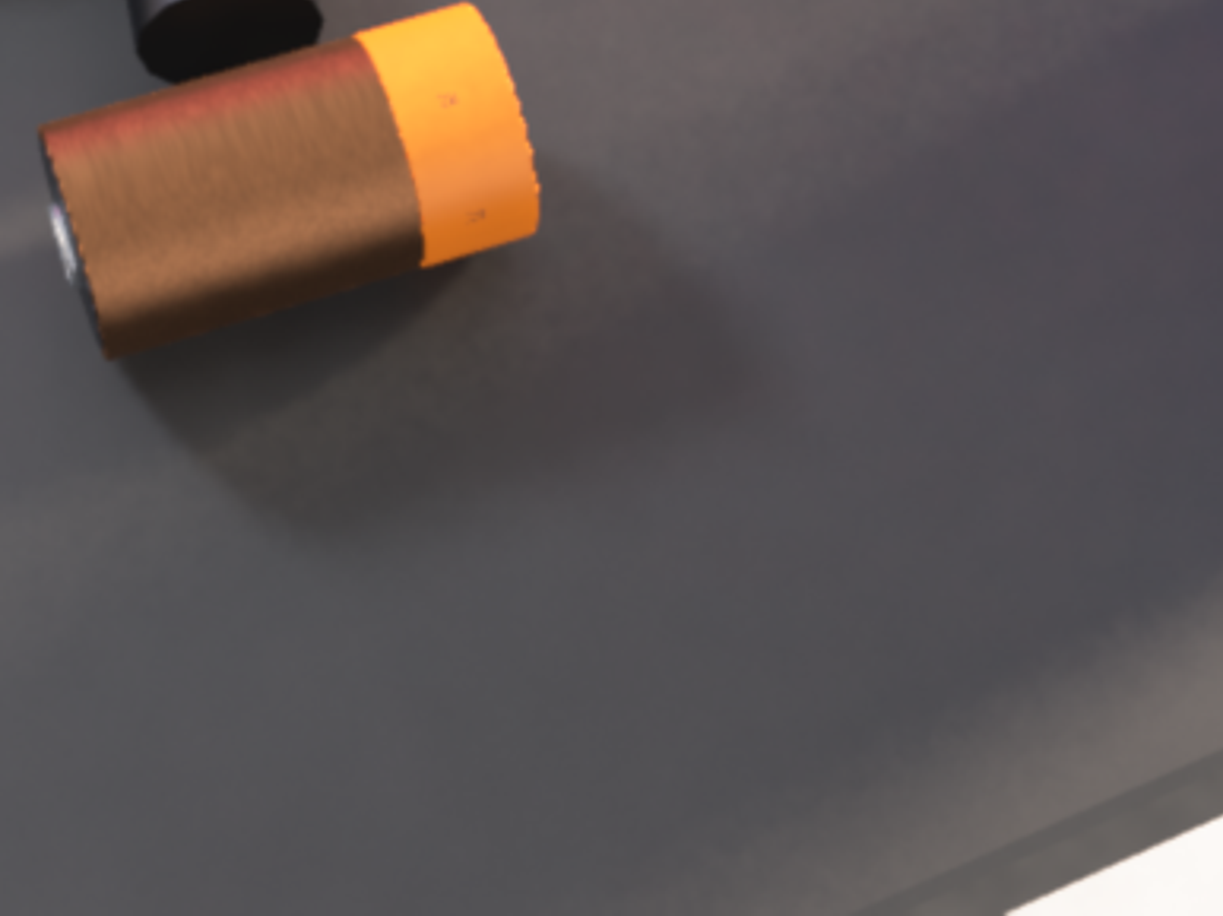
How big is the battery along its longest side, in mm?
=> 63
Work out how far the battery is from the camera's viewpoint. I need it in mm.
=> 403
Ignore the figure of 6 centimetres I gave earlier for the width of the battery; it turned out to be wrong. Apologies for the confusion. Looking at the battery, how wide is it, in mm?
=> 32
